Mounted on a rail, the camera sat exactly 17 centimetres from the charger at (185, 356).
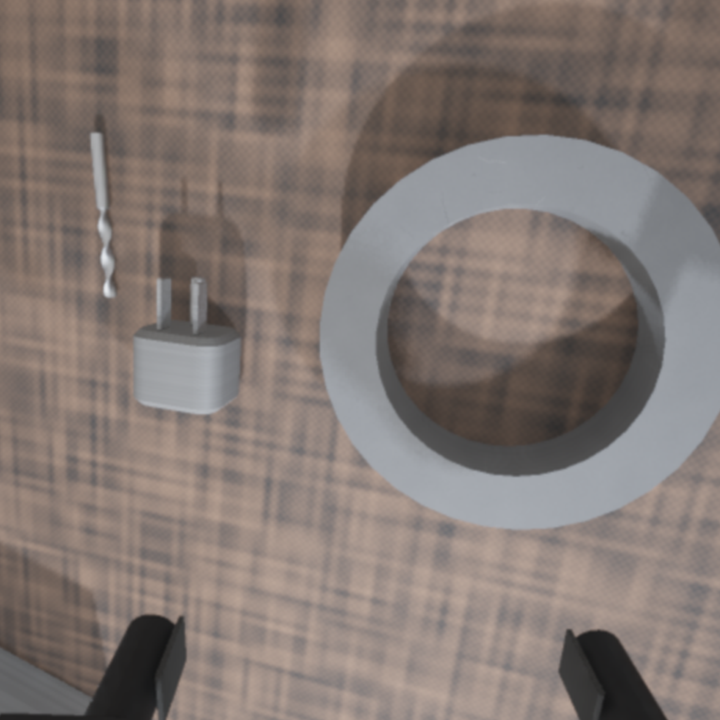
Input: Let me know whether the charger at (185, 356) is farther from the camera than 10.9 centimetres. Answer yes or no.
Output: Yes.
